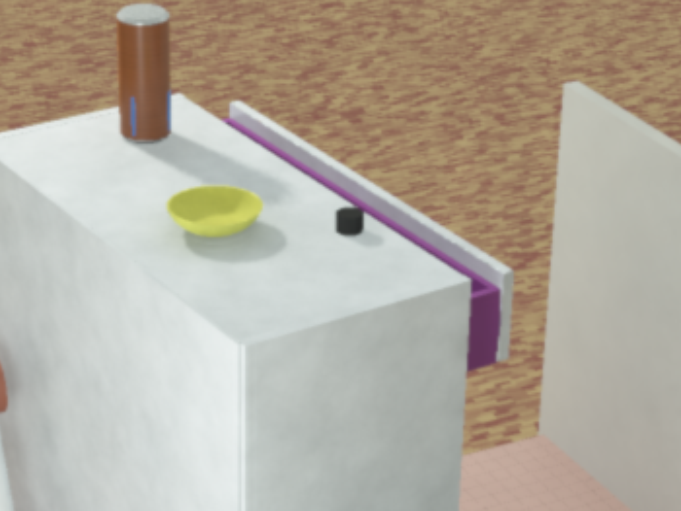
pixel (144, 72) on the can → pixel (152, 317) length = 1 foot
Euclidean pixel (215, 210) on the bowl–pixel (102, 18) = 14 feet
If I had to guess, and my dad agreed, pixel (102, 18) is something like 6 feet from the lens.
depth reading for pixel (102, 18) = 20 feet
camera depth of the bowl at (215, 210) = 7 feet
